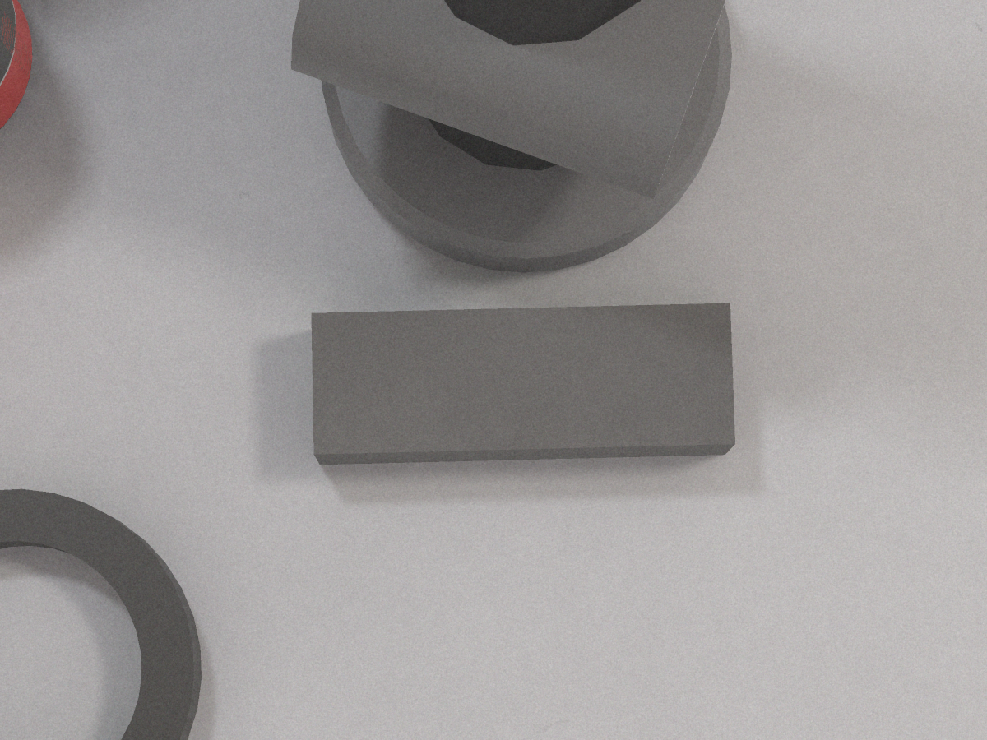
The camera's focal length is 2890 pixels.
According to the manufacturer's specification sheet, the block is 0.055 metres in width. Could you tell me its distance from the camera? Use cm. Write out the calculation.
True span ≈ 5.5 cm (given)
Opposite edges: (521, 308), (524, 459)
Apparent span = √((524 - 521)² + (459 - 308)²) = 151 px
Depth = focal length · true span / apparent span = 2890 · 5.5 / 151 = 105.3 cm
